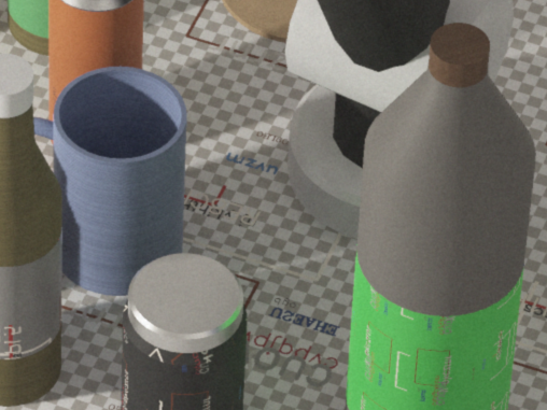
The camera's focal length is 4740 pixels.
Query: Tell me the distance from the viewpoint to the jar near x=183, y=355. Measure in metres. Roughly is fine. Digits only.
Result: 2.5
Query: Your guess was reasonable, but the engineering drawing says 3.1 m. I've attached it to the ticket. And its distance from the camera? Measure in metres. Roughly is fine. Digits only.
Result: 3.1
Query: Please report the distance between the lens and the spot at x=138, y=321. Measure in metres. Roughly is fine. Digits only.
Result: 3.1
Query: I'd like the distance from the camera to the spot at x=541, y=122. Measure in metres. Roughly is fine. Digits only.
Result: 3.4
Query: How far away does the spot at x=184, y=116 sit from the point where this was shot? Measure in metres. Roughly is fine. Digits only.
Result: 3.2
